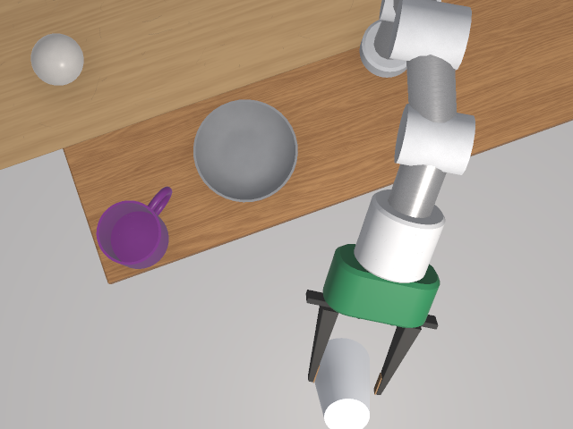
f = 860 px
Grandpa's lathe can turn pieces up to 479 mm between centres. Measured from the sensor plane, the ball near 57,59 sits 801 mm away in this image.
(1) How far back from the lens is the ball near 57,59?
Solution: 801 mm
